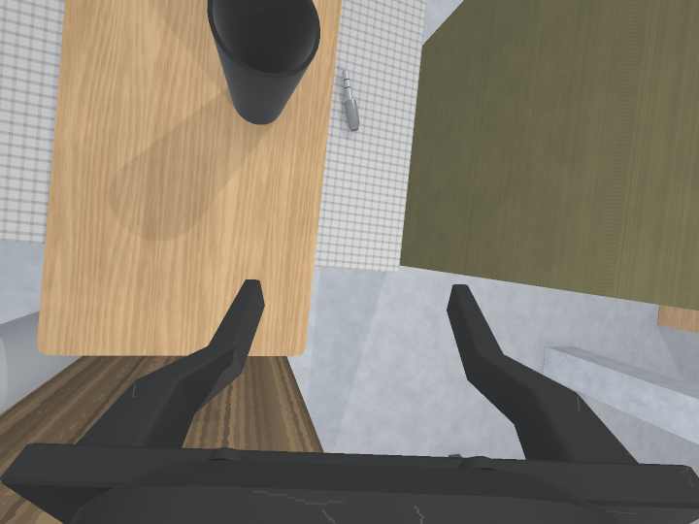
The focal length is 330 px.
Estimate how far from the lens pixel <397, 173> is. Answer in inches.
Pixel <397, 173> has a depth from the camera of 14.1 inches.
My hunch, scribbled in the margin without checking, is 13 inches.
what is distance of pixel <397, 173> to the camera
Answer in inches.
The distance from the camera to pixel <397, 173> is 14.1 inches.
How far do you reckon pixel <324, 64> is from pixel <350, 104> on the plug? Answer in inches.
The distance from pixel <350, 104> on the plug to pixel <324, 64> is 1.8 inches.
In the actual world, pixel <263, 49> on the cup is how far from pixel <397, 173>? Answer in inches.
Between pixel <263, 49> on the cup and pixel <397, 173>, the distance is 6.7 inches.
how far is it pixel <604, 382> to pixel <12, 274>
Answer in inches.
The Euclidean distance from pixel <604, 382> to pixel <12, 274> measures 78 inches.
